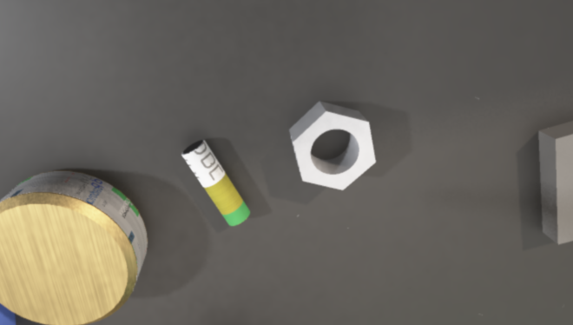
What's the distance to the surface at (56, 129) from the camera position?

0.218 metres

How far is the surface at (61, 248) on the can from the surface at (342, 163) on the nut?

0.153 metres

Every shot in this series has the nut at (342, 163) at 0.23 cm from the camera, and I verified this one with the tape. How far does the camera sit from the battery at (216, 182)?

0.224 metres

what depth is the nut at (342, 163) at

It looks closer to 0.23 metres, so I'd double-check that 0.23 cm.

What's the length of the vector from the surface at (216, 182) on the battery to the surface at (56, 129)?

0.09 metres

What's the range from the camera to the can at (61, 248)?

0.207 metres

